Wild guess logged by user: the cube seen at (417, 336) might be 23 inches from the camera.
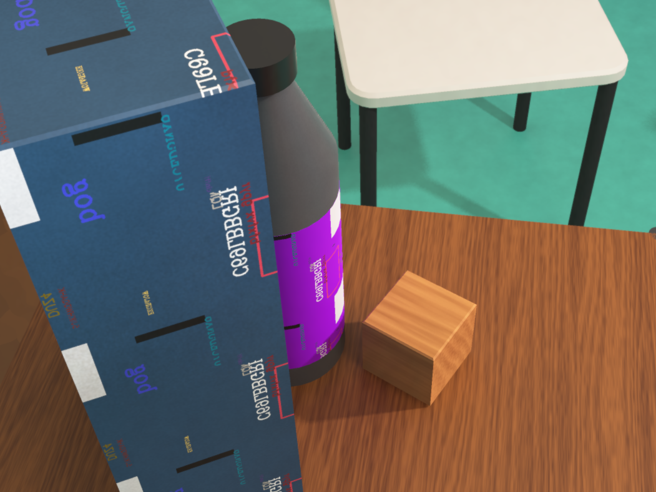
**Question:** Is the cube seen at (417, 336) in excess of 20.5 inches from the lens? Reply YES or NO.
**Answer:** NO.

